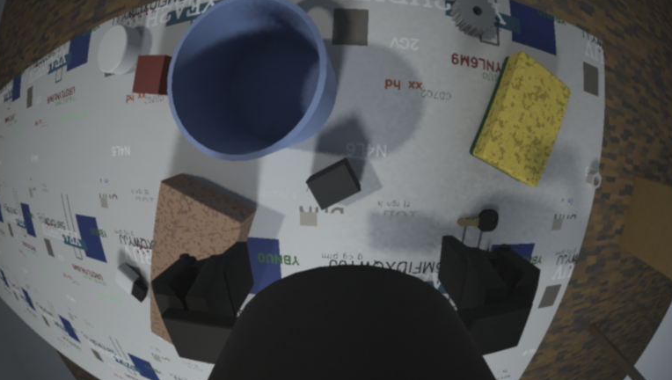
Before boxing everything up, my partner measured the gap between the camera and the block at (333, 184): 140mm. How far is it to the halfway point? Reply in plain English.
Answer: It works out to 70mm.
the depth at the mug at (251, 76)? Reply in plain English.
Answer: It's 143mm away.
